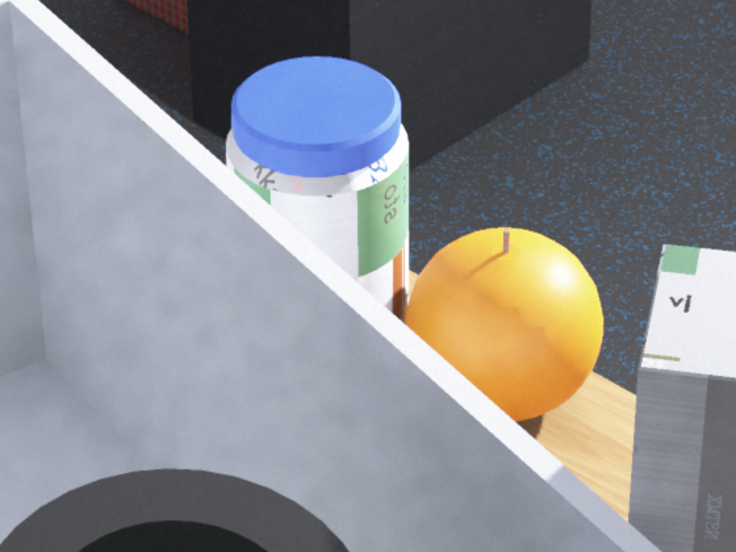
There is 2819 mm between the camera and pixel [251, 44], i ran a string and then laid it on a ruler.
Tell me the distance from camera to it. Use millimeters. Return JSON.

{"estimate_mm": 2819}

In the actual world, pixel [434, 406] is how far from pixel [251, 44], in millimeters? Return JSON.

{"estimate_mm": 1859}

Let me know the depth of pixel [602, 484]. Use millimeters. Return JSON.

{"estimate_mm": 1241}

